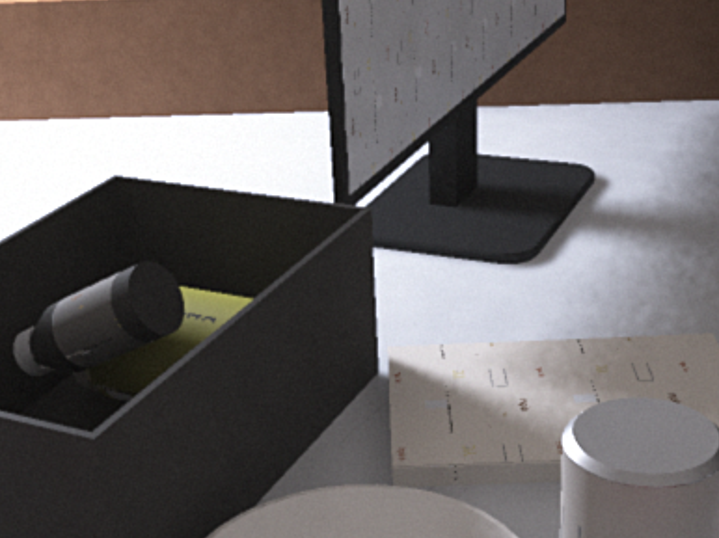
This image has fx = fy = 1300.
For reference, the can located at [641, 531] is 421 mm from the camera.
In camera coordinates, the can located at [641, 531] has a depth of 421 mm.
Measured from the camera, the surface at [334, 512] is 513 mm away.
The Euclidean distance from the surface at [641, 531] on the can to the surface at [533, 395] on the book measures 183 mm.
